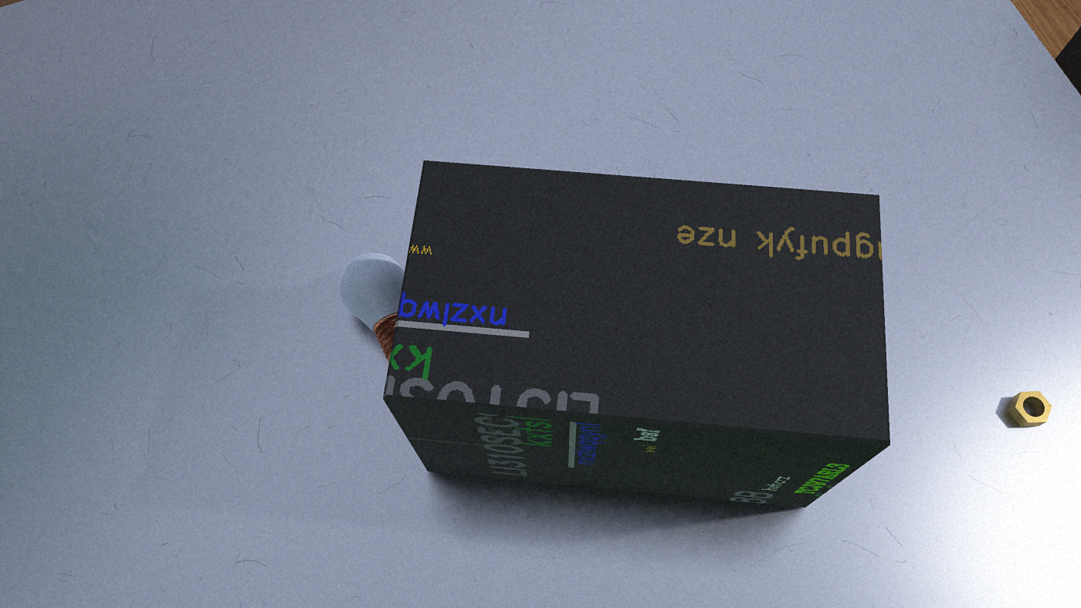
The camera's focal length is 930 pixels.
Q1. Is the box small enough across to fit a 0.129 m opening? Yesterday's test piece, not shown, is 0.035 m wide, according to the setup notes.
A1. Yes

